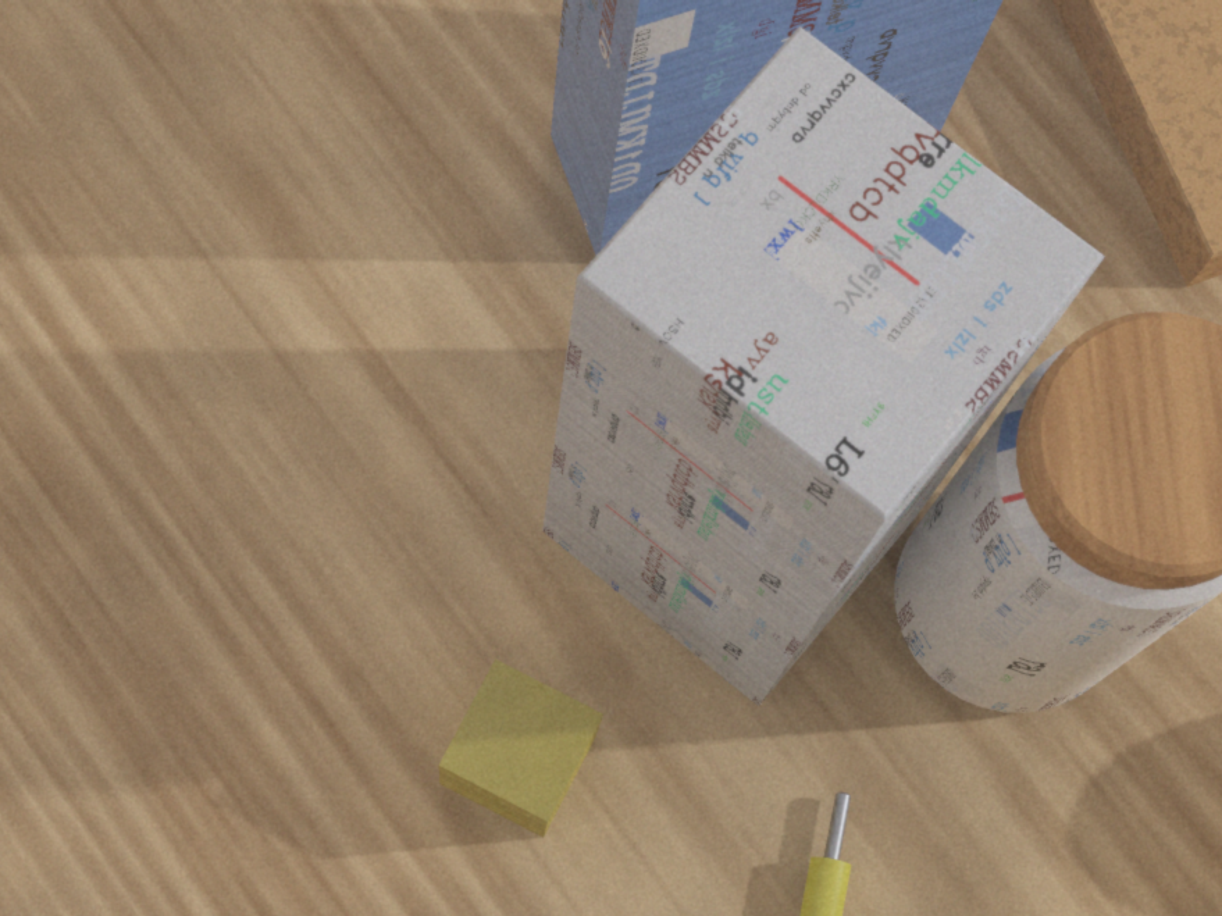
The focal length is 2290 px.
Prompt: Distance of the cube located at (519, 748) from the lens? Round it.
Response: approximately 22 in

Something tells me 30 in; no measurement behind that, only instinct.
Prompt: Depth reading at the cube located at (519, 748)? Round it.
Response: approximately 22 in

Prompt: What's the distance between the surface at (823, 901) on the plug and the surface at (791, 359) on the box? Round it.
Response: approximately 8 in

